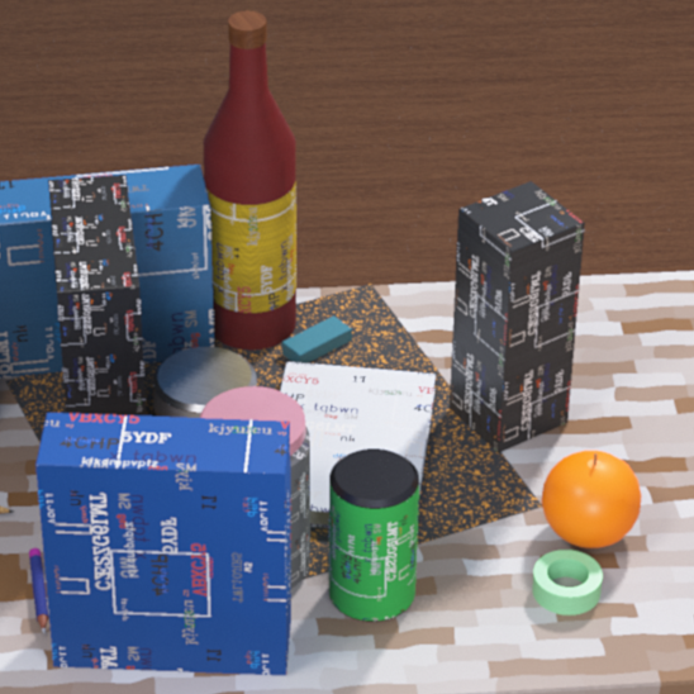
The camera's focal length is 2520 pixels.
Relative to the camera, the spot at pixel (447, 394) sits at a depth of 2.1 metres.
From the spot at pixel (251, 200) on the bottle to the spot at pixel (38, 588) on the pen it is 0.37 metres.
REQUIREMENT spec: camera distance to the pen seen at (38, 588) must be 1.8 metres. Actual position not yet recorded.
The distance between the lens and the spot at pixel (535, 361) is 2.01 metres.
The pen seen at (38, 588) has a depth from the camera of 1.9 metres.
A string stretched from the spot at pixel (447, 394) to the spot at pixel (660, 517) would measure 0.22 metres.
